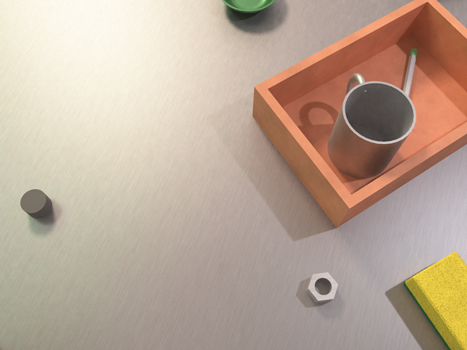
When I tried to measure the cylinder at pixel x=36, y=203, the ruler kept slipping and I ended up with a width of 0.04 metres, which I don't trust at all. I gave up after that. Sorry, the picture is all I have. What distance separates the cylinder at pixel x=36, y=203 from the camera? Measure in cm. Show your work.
Actual span ≈ 3.9 cm
Endpoints: (25, 193), (47, 215)
Span in the image = √((47 − 25)² + (215 − 193)²) = 31 px
Focal length ≈ 470 px
Depth = focal length × actual span ÷ span in the image = 470 × 3.9 ÷ 31 = 59.1 cm
